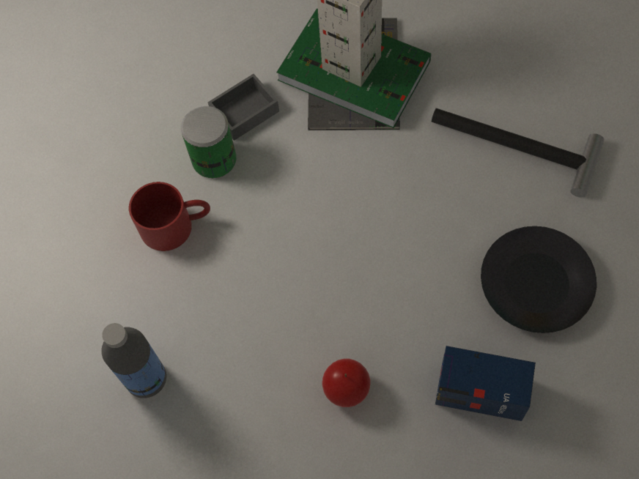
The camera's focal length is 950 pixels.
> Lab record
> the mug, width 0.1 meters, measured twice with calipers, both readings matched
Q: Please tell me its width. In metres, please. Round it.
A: 0.1
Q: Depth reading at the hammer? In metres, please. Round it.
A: 1.5
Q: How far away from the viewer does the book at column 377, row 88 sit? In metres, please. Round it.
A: 1.5
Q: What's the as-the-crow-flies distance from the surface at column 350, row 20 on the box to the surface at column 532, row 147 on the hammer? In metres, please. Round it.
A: 0.4
